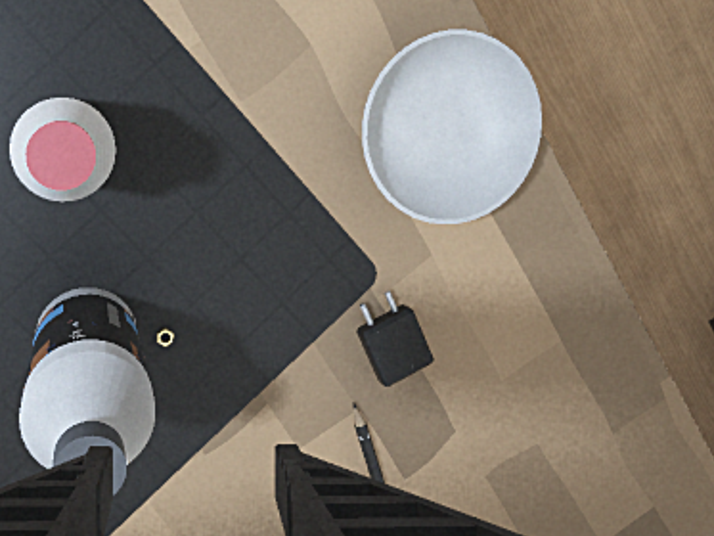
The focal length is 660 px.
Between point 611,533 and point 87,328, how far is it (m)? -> 0.457 metres
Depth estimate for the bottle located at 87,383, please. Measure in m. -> 0.284 metres
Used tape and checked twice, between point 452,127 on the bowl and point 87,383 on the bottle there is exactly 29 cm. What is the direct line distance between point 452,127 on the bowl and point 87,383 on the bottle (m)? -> 0.29 metres
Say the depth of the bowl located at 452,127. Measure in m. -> 0.457 metres
